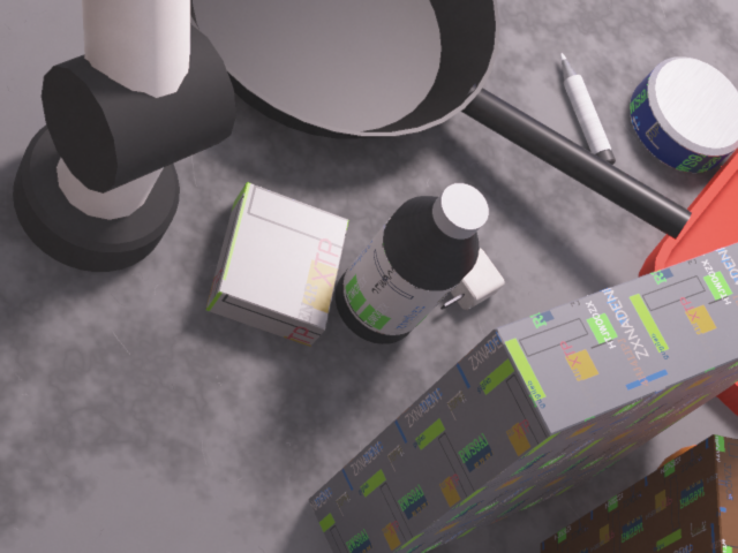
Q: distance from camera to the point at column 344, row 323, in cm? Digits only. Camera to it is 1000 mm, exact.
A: 100
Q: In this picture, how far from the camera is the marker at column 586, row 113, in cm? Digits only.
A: 113.6
